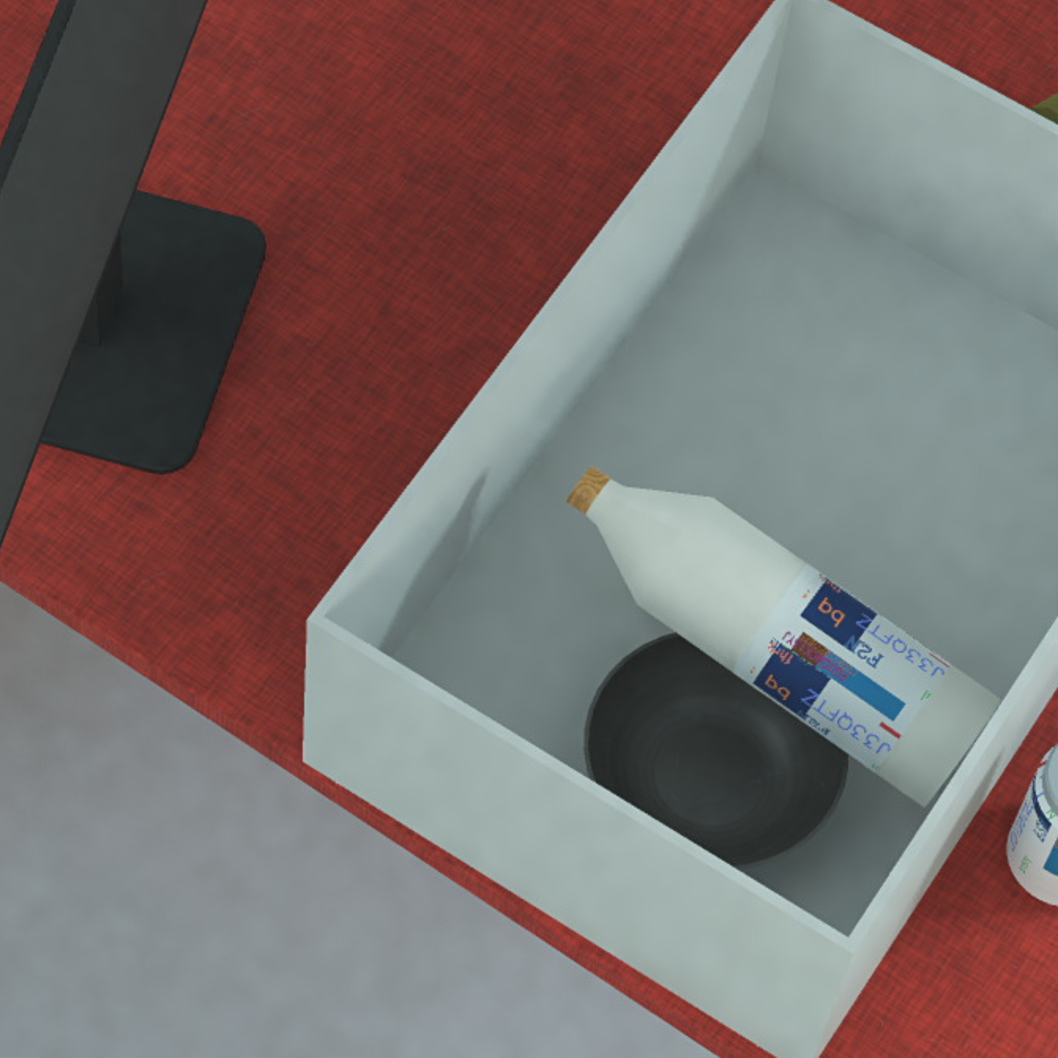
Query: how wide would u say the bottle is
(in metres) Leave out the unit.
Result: 0.09
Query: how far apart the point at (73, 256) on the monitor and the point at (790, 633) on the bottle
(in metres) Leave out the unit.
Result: 0.53
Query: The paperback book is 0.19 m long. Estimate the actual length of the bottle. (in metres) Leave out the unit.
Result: 0.31
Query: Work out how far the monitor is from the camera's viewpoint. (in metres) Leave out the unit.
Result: 2.56
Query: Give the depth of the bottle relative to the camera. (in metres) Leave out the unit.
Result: 2.54
